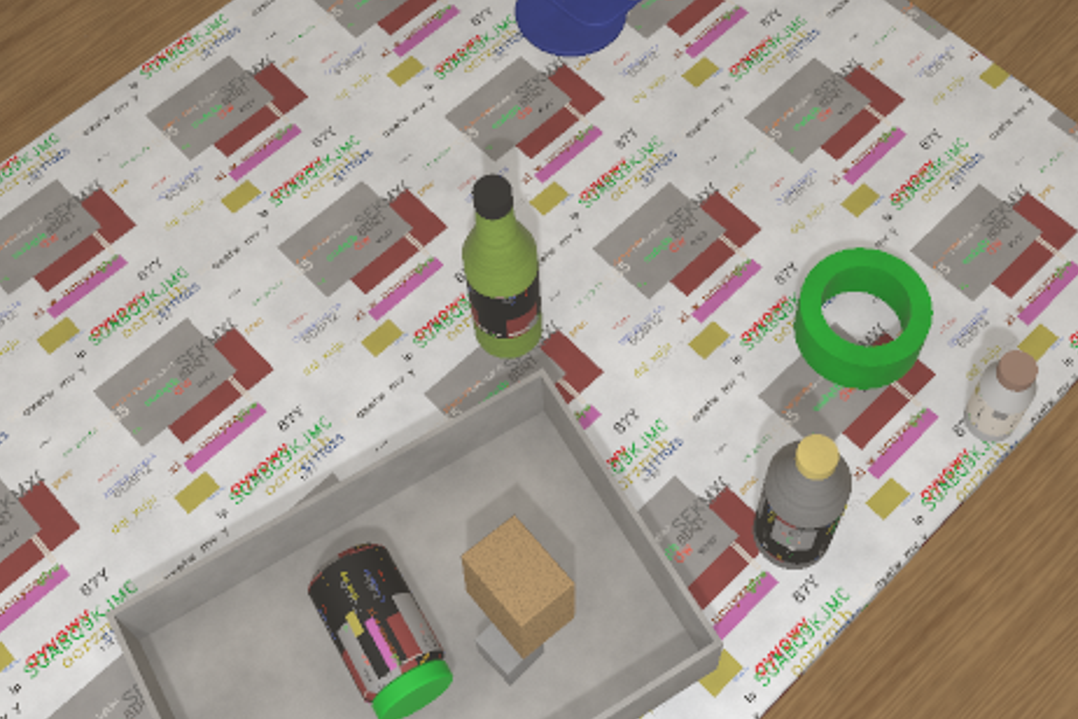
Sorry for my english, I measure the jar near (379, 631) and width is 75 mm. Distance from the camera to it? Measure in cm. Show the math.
True size = 7.5 cm, as given
Edges: (338, 653), (418, 609)
Apparent size = √((418 - 338)² + (653 - 609)²) = 91 px
Focal length ≈ 1520 px
Distance = focal length · true size / apparent size = 1520 · 7.5 / 91 = 125.3 cm
